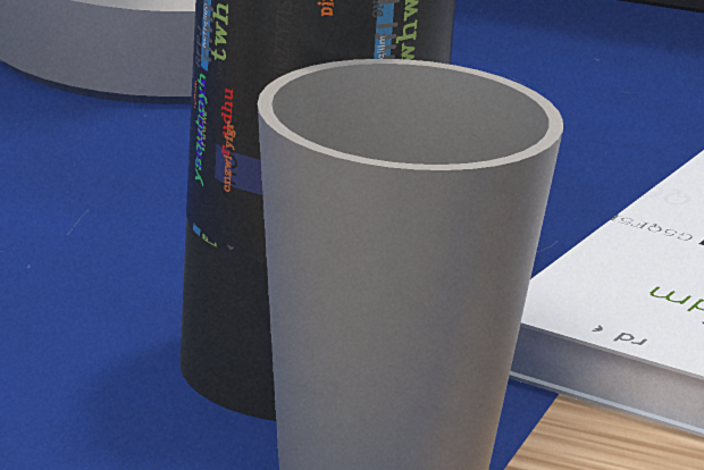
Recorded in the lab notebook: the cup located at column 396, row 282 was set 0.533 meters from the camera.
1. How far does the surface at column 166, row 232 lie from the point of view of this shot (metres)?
0.699
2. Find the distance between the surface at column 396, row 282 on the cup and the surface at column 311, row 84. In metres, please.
0.055
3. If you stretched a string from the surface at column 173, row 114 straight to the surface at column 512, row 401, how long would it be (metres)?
0.187
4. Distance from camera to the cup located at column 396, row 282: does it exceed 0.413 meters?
yes
